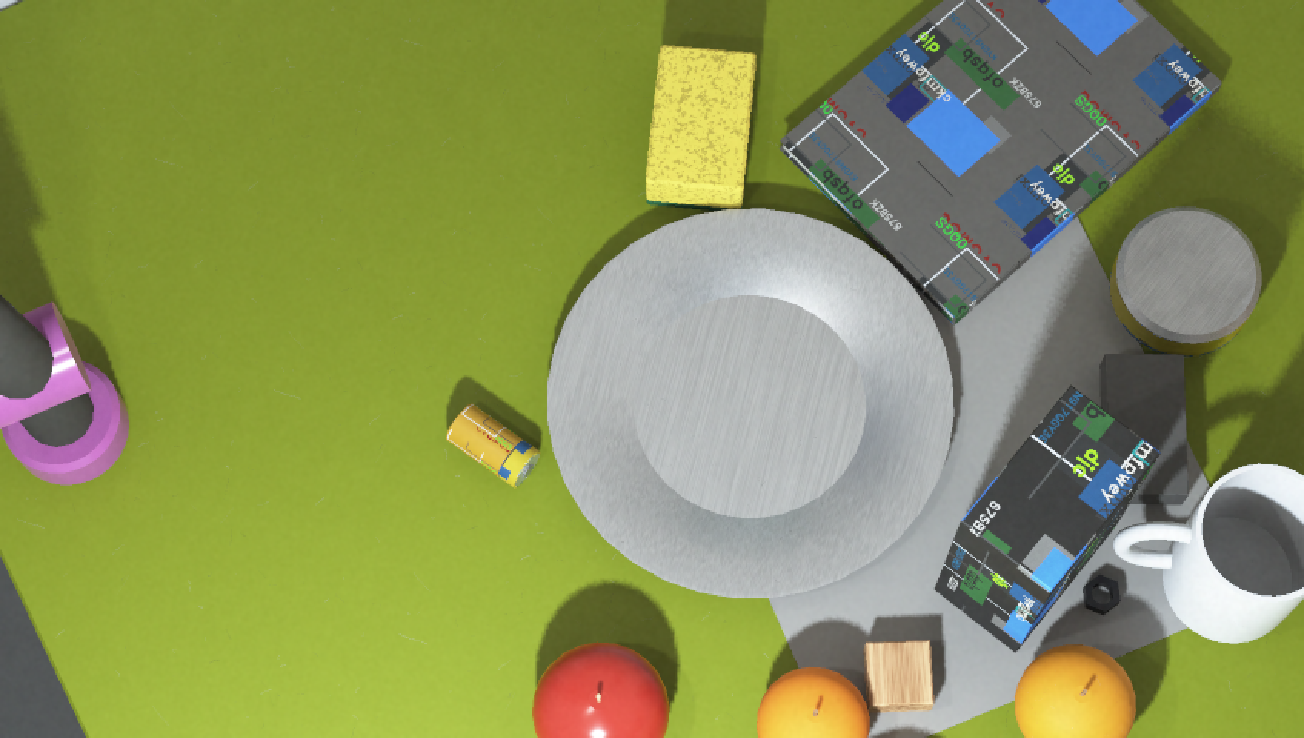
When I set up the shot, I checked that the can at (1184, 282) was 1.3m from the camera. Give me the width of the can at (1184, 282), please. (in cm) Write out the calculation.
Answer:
Distance = 130.0 cm (as stated)
Edges: (1119, 249), (1249, 313)
Span in pixels = √((1249 - 1119)² + (313 - 249)²) = 145 px
Focal length ≈ 2780 px
Real span = distance × span in pixels / focal length = 130.0 × 145 / 2780 = 6.8 cm
